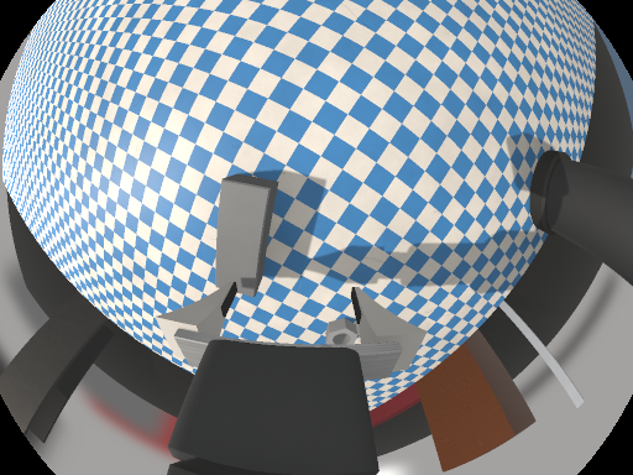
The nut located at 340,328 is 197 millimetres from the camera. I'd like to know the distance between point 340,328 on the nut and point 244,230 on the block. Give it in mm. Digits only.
129
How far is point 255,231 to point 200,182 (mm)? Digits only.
69
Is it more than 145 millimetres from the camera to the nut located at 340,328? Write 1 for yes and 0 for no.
1
